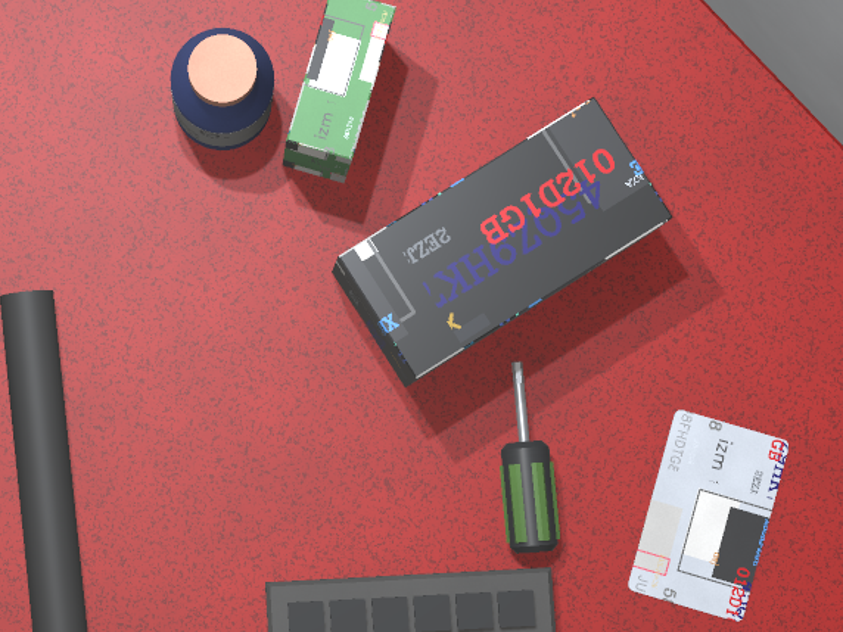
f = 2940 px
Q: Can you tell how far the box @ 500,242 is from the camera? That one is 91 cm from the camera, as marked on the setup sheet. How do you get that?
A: Distance ≈ 91.0 cm (your figure)
Answer: 91.0 cm
